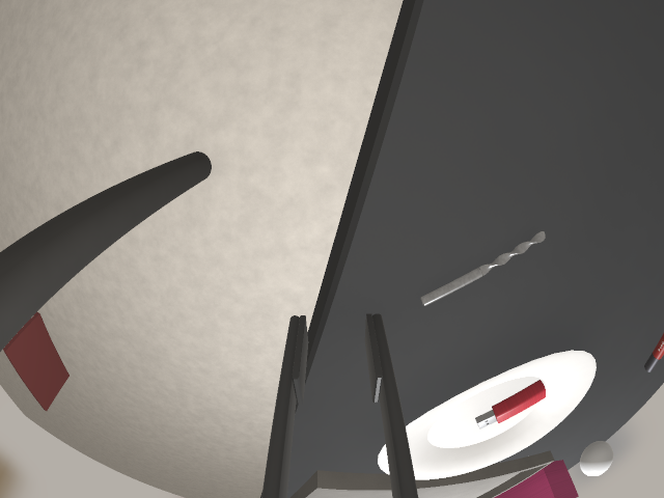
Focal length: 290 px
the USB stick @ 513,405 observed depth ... 5 inches
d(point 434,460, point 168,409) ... 71 inches
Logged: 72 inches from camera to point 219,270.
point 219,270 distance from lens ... 72 inches
